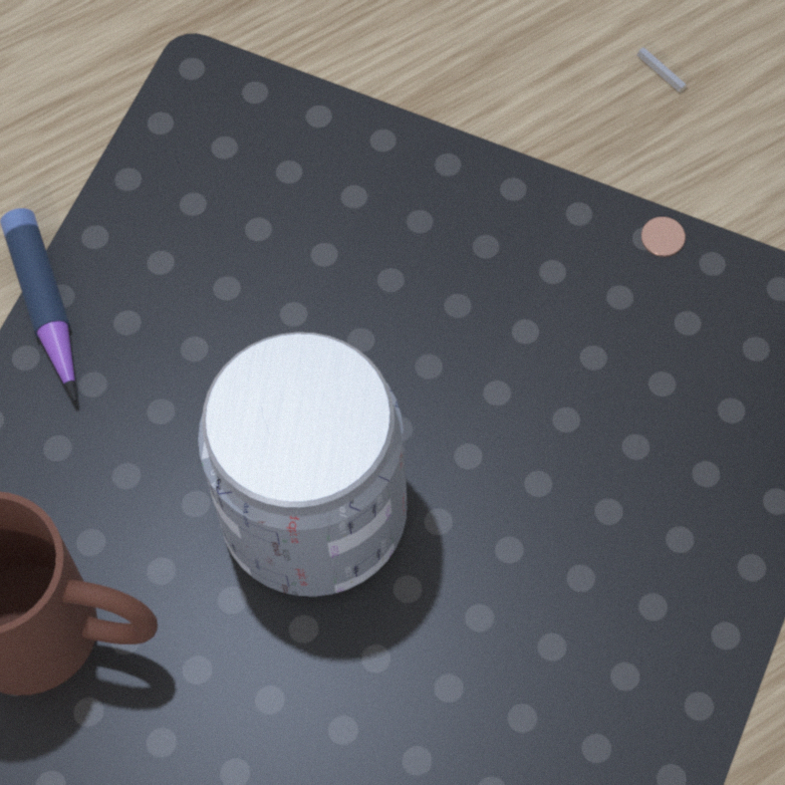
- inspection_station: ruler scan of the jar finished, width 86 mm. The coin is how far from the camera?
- 1025 mm
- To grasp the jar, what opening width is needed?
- 86 mm
